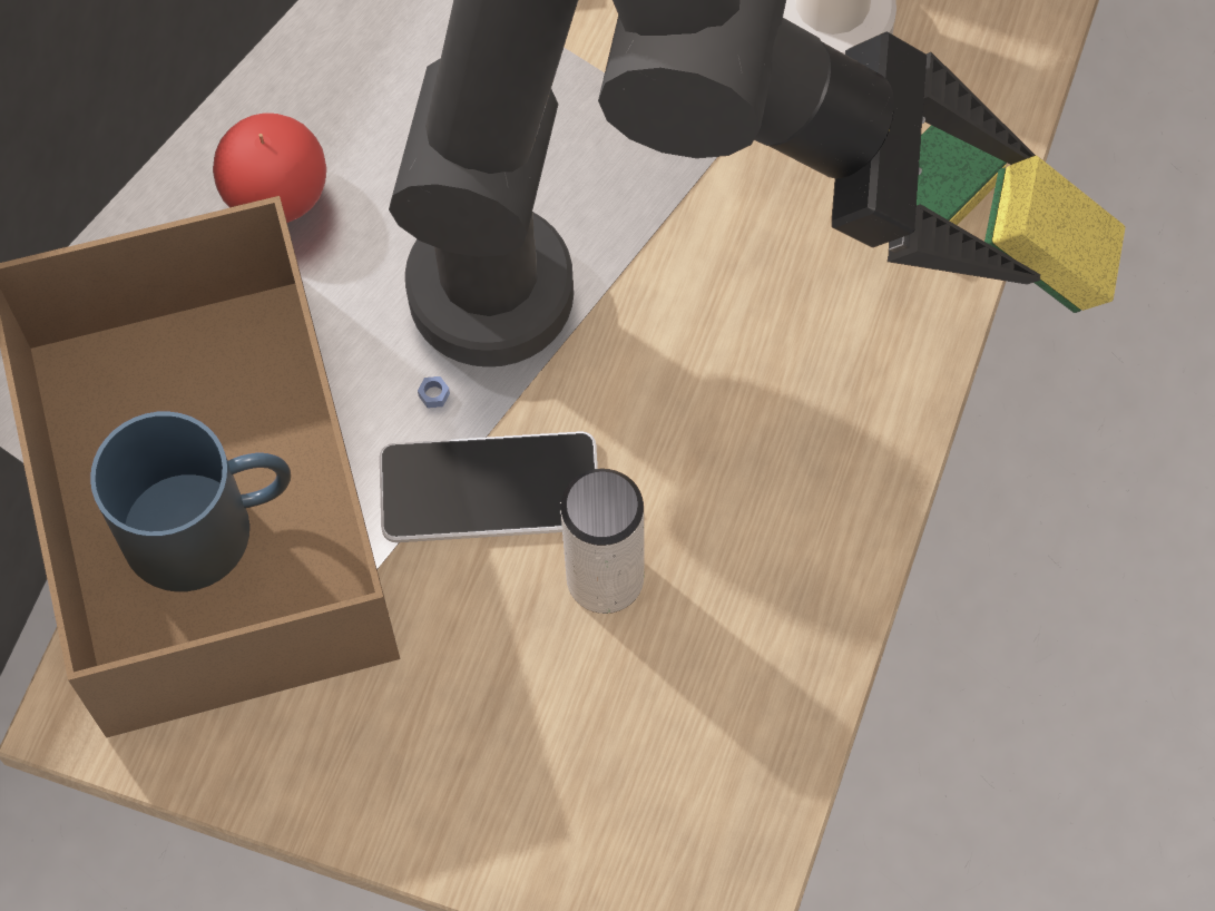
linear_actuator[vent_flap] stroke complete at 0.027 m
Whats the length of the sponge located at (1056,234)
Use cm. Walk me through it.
Distance ≈ 157.5 cm
Endpoints: (996, 187), (1115, 283)
Apparent size = √((1115 − 996)² + (283 − 187)²) = 153 px
Focal length ≈ 2510 px
Physical size = distance × apparent size / focal length = 157.5 × 153 / 2510 = 9.6 cm
